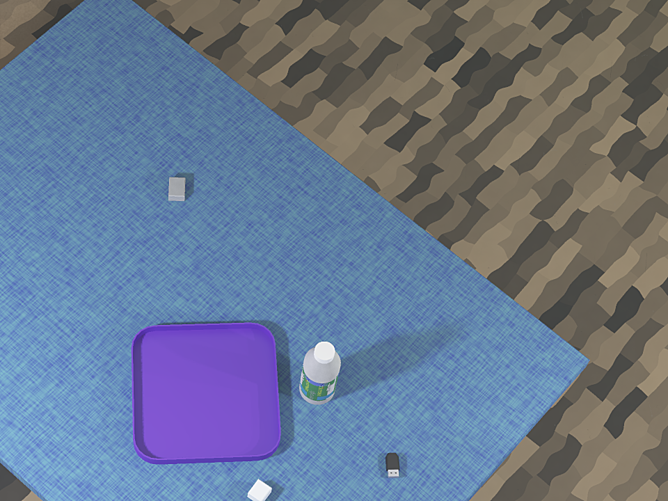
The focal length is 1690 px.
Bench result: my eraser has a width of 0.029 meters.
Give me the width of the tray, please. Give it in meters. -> 0.22
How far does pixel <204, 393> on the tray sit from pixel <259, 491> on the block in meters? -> 0.18
